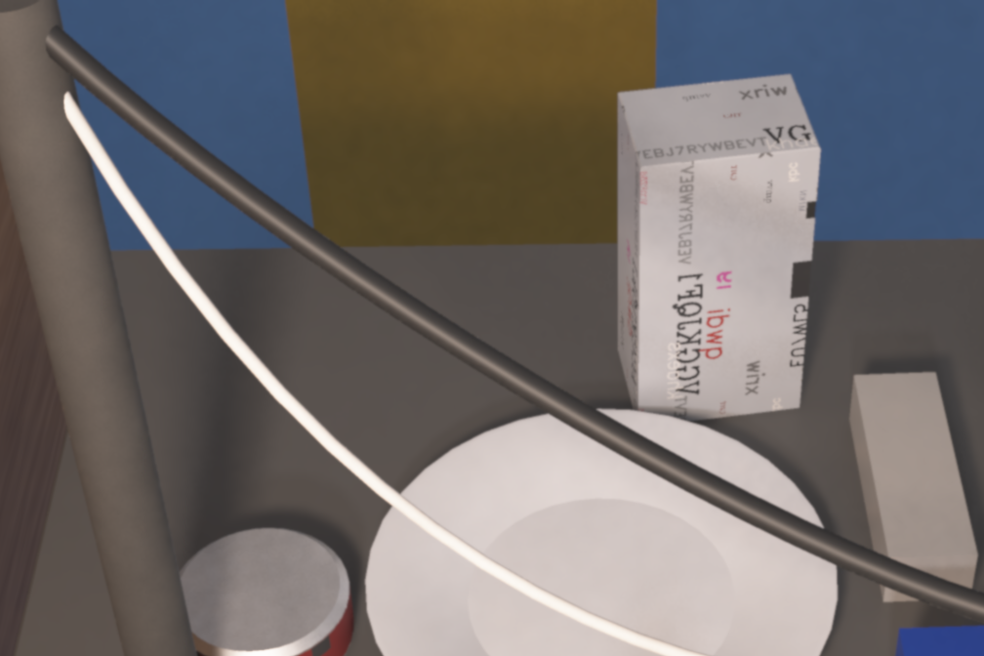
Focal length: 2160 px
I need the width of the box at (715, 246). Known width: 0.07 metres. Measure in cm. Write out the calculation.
Physical size = 7.0 cm (as stated)
No estimate is needed, so the answer is 7.0 cm.
